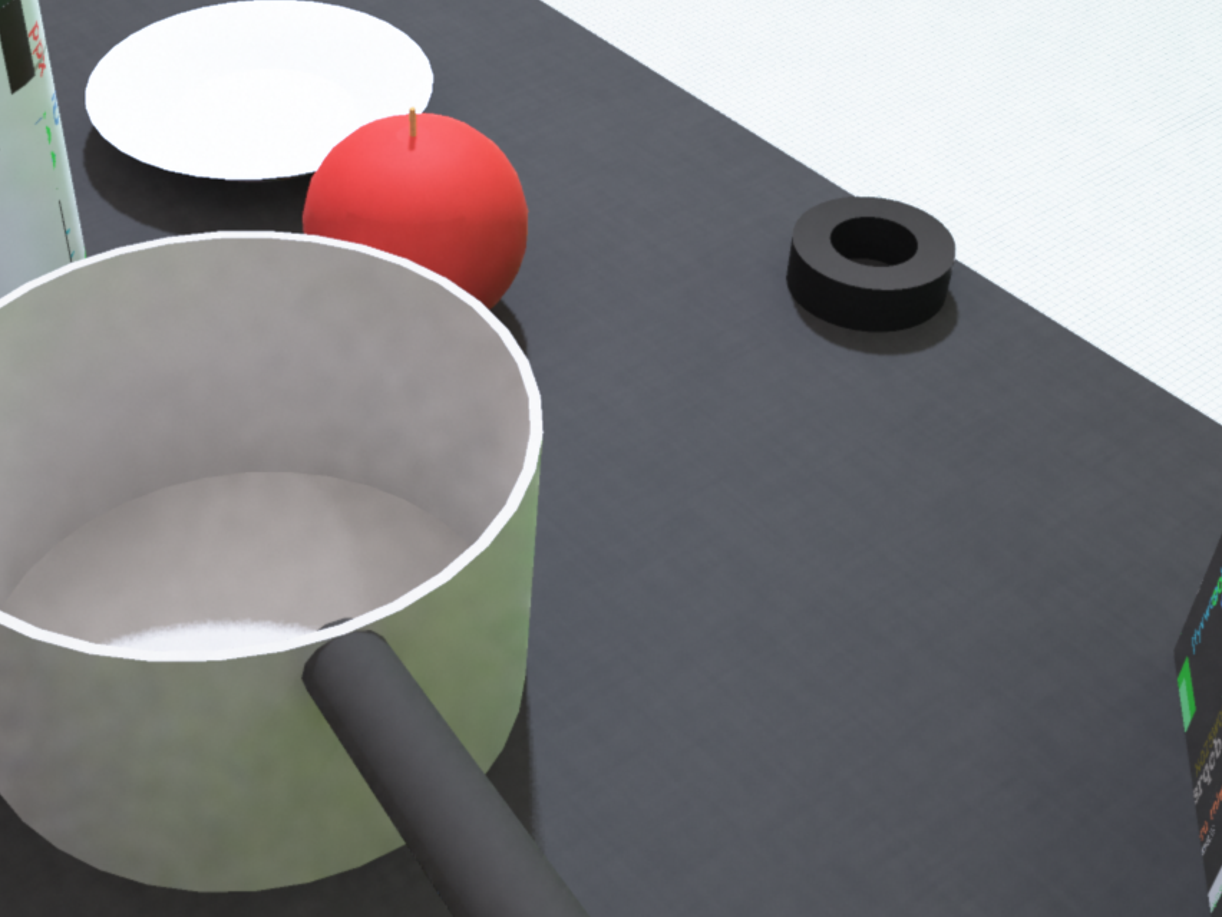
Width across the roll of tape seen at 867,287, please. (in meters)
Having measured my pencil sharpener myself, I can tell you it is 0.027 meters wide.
Looks like 0.057 meters.

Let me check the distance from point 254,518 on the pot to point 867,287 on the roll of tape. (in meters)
It comes to 0.234 meters.

